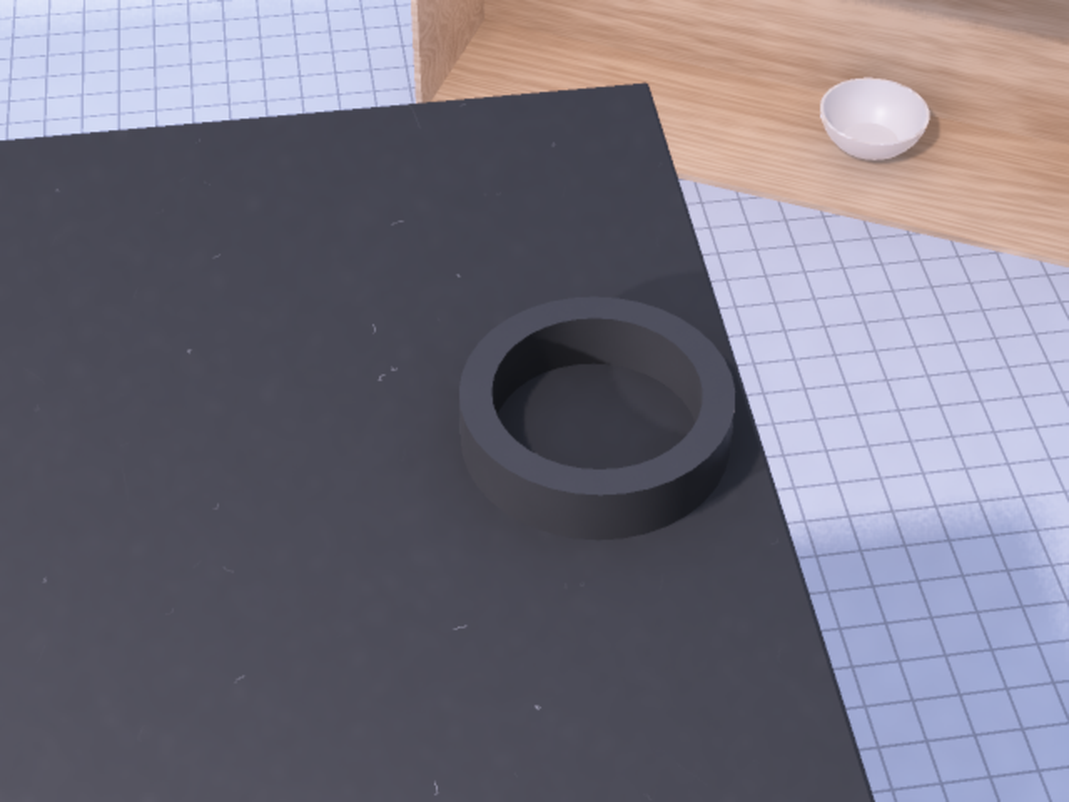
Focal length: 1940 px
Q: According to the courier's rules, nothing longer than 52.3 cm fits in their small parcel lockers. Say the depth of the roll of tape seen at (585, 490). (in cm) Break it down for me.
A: True size ≈ 9.7 cm
Opposite edges: (460, 418), (732, 418)
Apparent size = 732 - 460 = 272 px
Depth = focal length · true size / apparent size = 1940 · 9.7 / 272 = 69.2 cm
